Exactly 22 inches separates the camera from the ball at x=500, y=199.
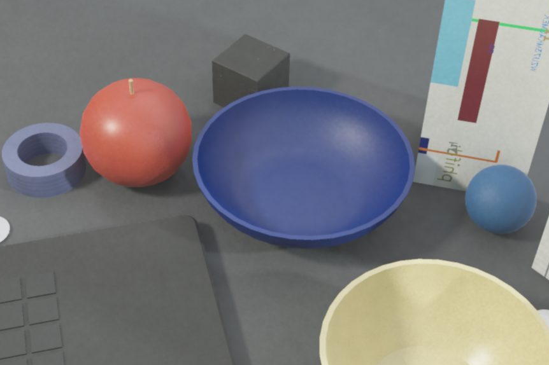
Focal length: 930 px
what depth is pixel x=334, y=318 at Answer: Depth: 19.2 inches.
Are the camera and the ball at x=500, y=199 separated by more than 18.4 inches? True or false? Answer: True
